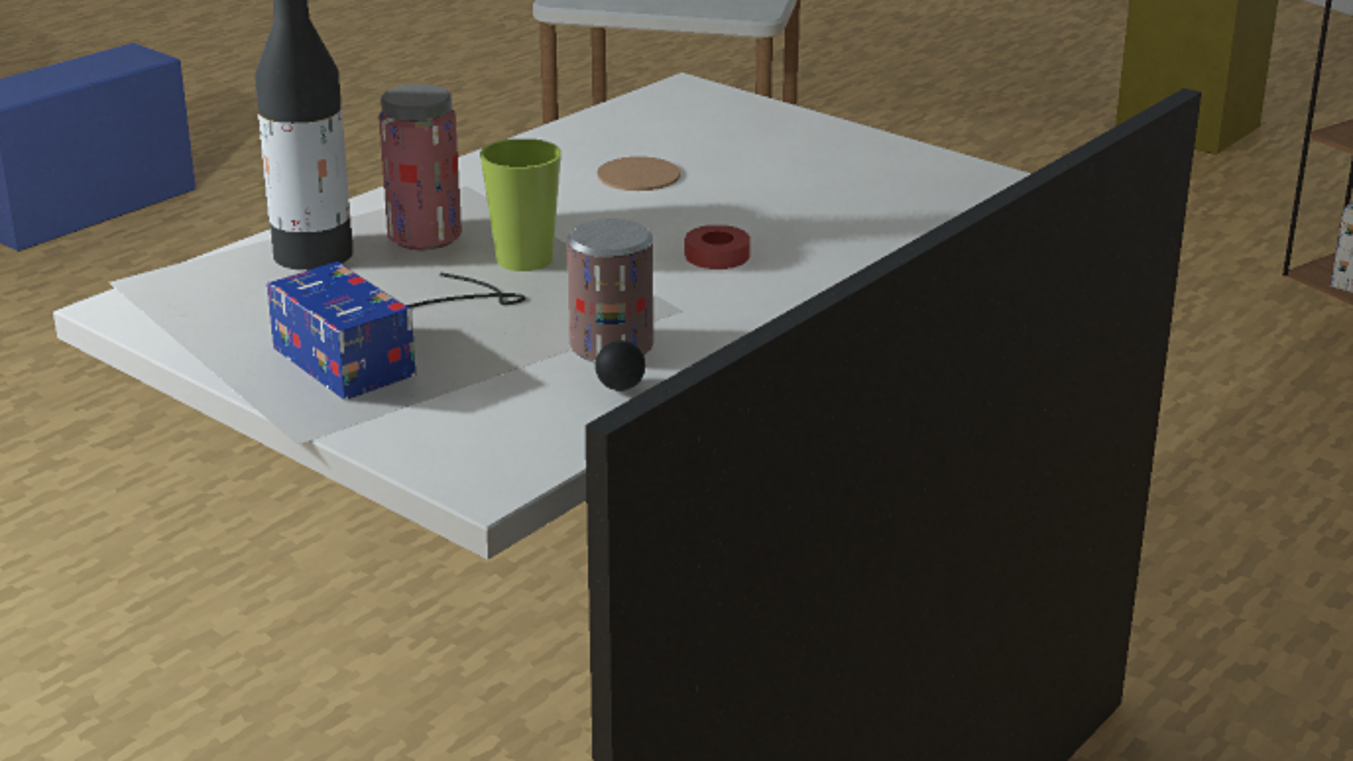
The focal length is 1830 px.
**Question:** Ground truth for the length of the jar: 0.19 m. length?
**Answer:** 0.19 m.

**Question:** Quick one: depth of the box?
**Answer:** Roughly 1.8 m.

